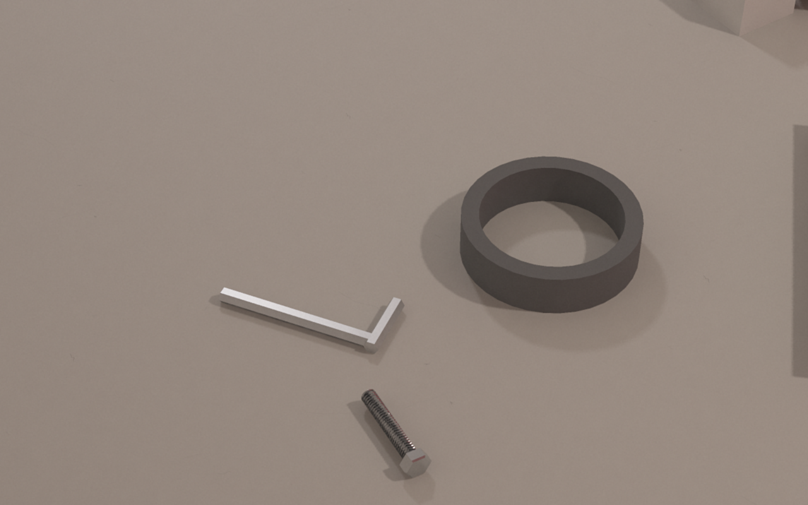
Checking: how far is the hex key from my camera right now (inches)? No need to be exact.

34 inches

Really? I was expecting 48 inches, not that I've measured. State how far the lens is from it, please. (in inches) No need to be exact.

34 inches

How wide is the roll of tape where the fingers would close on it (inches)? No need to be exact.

4 inches

